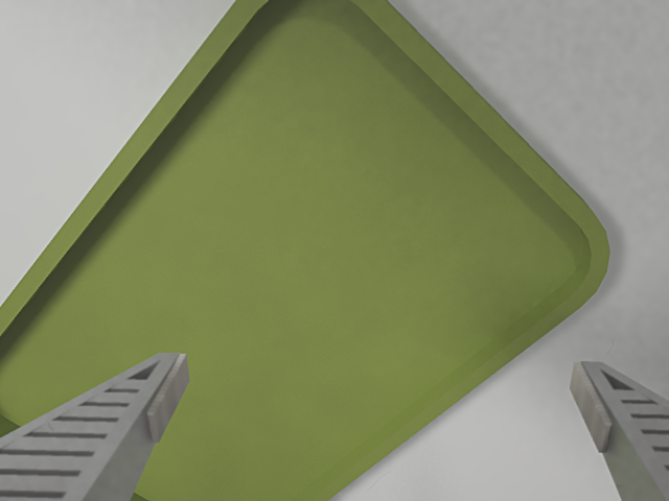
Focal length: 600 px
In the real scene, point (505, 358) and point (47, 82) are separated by 0.199m, point to point.
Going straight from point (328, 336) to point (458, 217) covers 0.075m.
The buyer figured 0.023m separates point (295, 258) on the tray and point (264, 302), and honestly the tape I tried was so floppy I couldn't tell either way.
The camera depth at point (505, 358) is 0.242m.
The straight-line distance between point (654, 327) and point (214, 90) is 0.198m.
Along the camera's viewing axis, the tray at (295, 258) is 0.238m out.
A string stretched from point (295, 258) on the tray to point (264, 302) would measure 0.024m.
